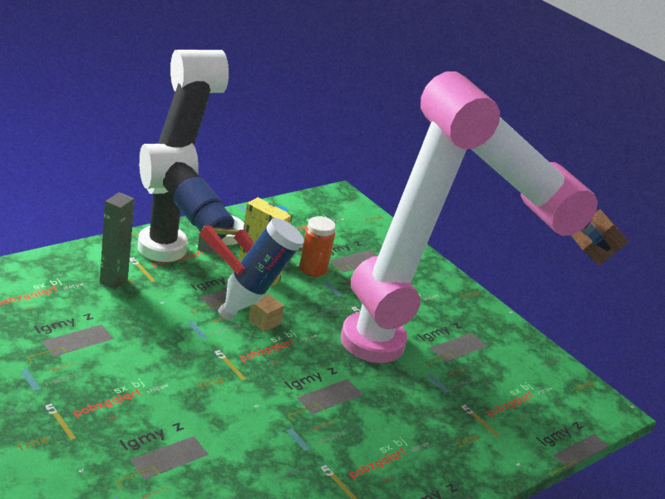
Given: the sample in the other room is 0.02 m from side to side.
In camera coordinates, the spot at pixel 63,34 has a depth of 4.95 m.
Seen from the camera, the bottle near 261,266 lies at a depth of 1.66 m.
